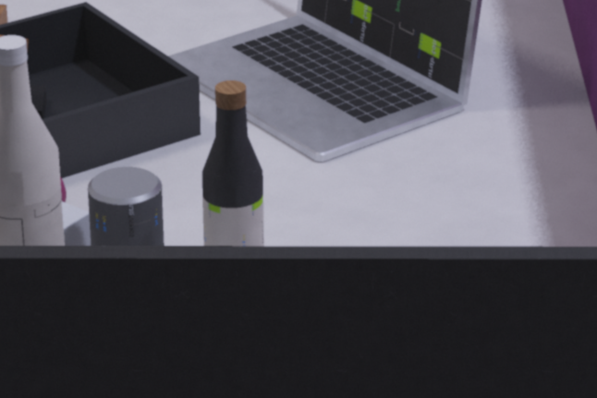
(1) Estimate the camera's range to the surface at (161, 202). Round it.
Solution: 2 m.
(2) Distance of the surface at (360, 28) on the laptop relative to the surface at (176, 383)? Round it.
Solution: Straight line: 0.9 m.
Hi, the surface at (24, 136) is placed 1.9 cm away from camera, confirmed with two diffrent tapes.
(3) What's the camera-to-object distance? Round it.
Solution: Roughly 1.9 m. The 1.9 cm figure must have the wrong number or unit.
